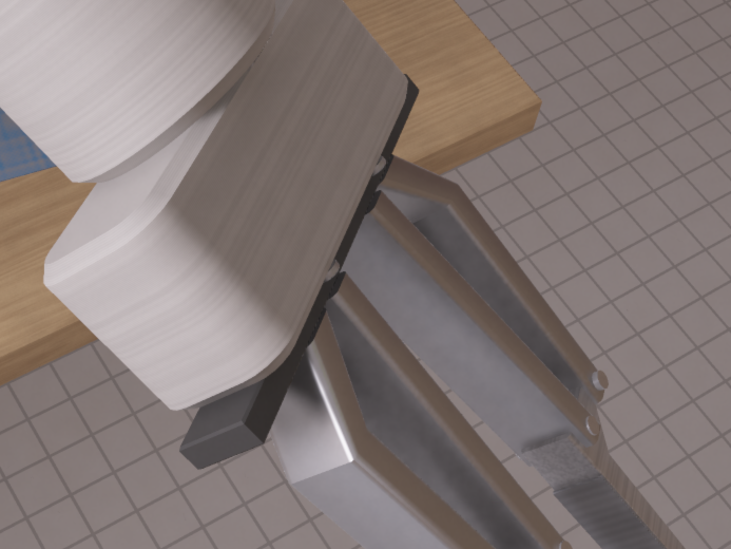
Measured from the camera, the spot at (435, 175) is 0.314 m away.
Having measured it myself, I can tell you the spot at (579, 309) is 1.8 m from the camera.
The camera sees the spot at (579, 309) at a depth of 1.8 m.
